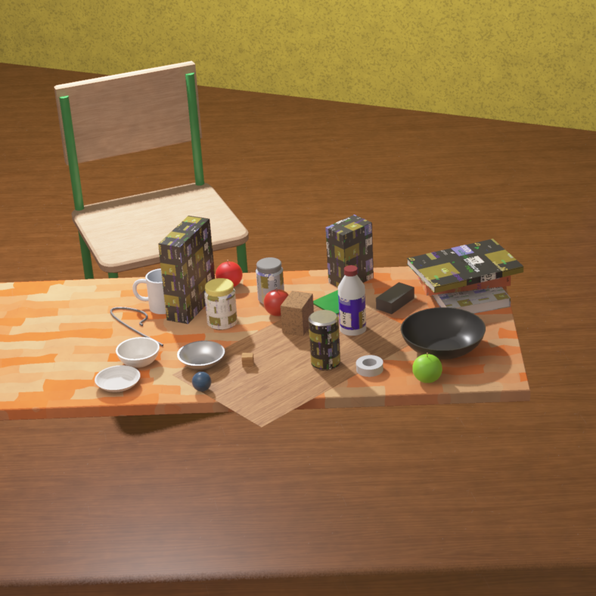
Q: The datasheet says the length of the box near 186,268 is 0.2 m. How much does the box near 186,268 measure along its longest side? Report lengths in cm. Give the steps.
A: Physical size = 20.0 cm (as stated)
There's nothing to calculate: the length is 20.0 cm.
